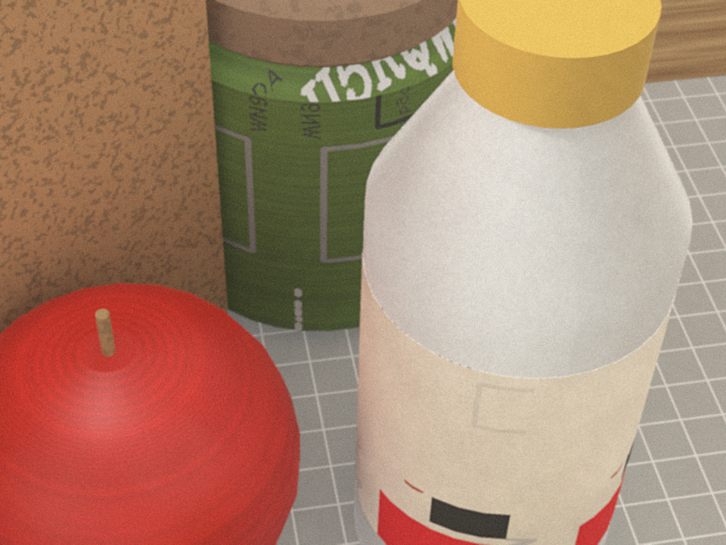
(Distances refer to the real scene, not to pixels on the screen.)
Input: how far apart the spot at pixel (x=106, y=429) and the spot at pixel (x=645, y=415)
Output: around 0.14 m
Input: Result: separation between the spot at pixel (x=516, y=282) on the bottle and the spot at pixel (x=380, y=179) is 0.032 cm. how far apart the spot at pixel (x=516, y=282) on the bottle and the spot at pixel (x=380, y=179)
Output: I think there's been a mix-up: it looks like 0.032 m, not 0.032 cm.
